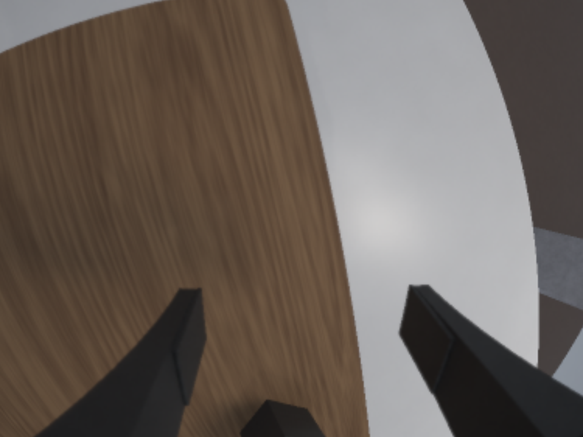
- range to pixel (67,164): 9 centimeters
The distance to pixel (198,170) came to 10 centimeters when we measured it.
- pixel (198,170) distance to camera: 10 centimeters
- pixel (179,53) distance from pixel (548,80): 258 centimeters
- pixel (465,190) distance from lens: 15 centimeters
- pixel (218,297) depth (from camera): 11 centimeters
